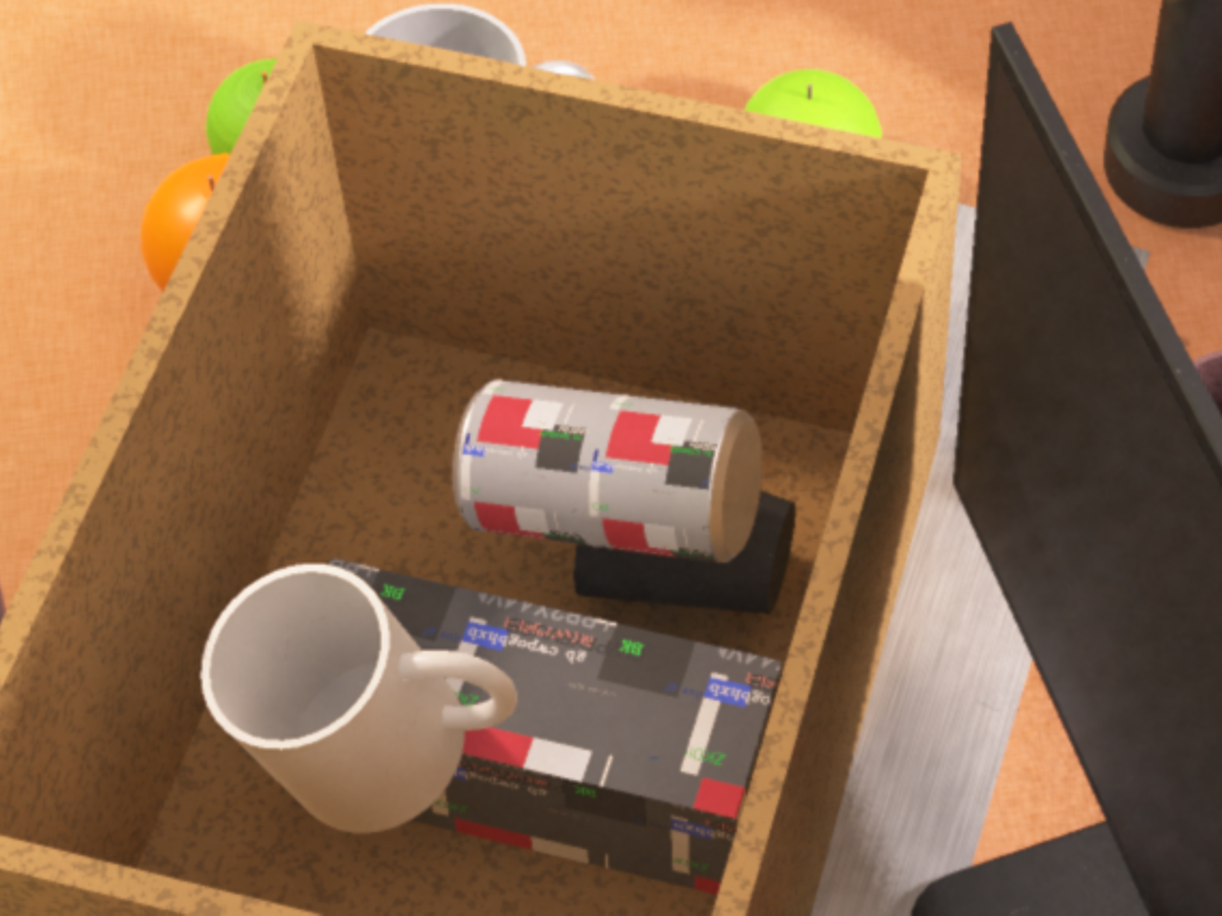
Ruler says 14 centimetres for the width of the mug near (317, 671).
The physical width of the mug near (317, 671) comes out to 14 centimetres.
